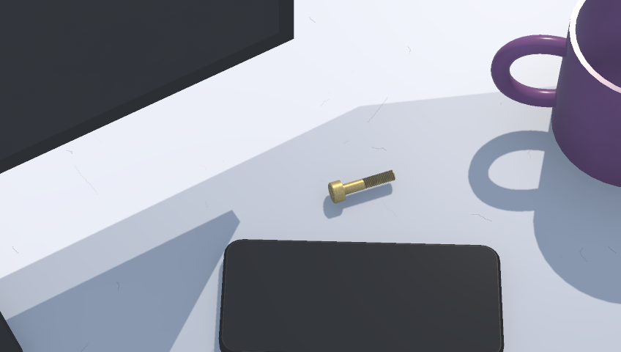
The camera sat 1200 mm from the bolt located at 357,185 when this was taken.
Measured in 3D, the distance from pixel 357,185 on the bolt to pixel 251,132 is 91 mm.
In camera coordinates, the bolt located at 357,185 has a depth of 1200 mm.
